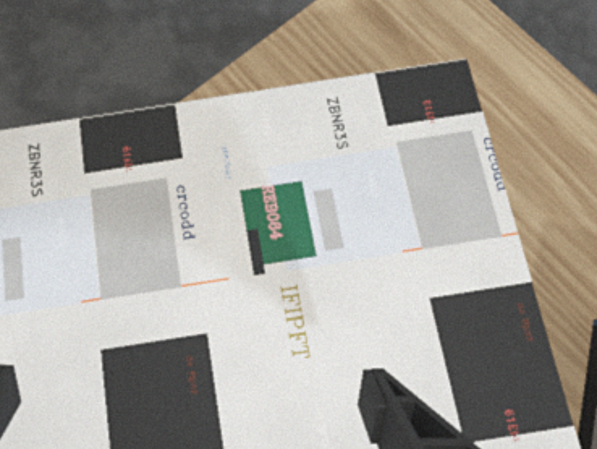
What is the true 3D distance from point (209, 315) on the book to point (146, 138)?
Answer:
3 inches.
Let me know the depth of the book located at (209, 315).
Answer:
7 inches.
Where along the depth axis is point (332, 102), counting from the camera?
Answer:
8 inches.
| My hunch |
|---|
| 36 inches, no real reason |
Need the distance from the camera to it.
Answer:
8 inches.
